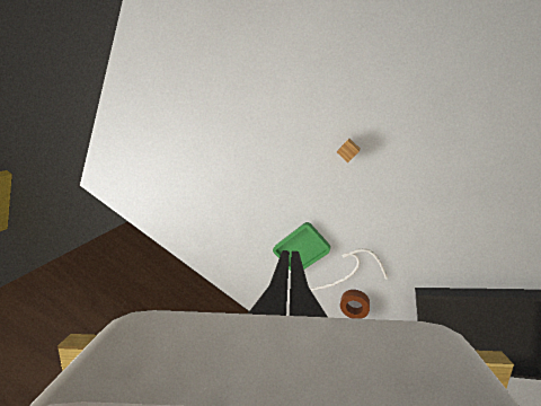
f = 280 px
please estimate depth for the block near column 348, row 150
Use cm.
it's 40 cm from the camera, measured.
40
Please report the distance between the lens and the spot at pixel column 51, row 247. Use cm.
224.5
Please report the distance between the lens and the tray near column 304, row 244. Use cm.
50.7
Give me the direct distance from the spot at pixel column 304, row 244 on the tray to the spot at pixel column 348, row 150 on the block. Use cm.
19.1
